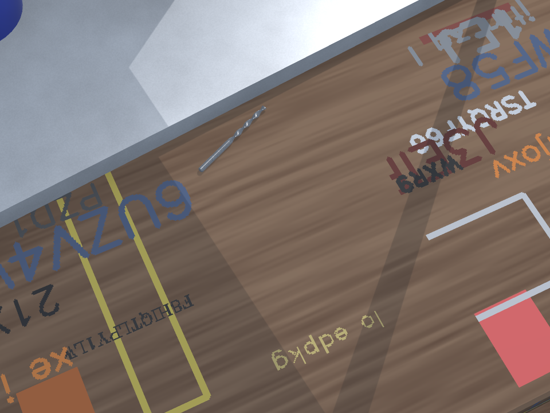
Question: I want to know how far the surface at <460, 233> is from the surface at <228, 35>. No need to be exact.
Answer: 17 centimeters

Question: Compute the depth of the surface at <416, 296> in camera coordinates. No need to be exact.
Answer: 43 centimeters

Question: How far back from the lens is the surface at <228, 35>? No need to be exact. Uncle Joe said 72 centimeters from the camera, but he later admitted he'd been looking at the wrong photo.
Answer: 48 centimeters

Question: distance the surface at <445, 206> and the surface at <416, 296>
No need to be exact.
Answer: 5 centimeters

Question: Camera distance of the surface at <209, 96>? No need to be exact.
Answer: 46 centimeters

